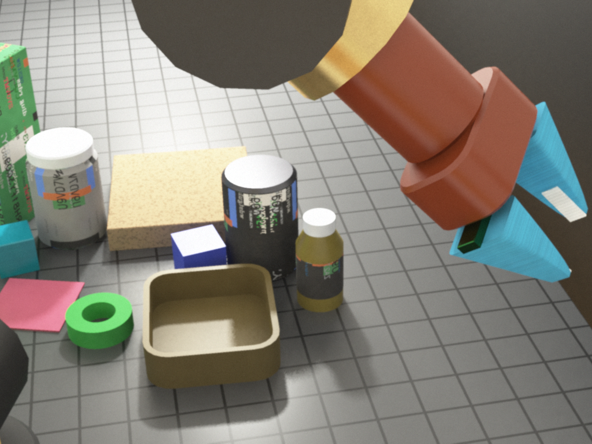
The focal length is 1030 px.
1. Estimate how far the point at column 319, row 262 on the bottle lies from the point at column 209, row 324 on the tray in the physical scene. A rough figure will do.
12 cm
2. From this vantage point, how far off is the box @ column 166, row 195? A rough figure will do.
113 cm
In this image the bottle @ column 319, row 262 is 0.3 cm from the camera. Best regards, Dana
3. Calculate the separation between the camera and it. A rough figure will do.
It looks closer to 96 cm, so I'd double-check that 0.3 cm.
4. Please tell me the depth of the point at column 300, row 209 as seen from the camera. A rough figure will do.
115 cm
